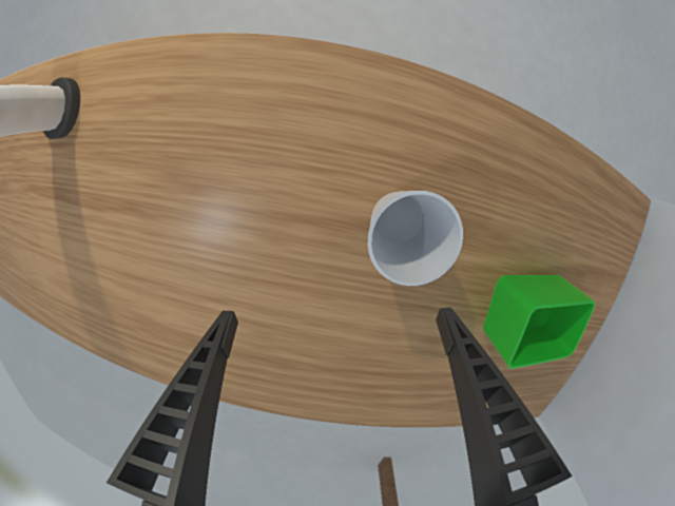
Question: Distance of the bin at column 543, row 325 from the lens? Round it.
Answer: ~36 centimeters

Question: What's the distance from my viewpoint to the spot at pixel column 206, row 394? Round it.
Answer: ~8 centimeters

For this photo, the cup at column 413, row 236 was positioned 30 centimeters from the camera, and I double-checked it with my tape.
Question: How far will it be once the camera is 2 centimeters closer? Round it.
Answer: 28 centimeters

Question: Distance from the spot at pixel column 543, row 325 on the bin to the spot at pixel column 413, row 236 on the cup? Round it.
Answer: ~28 centimeters

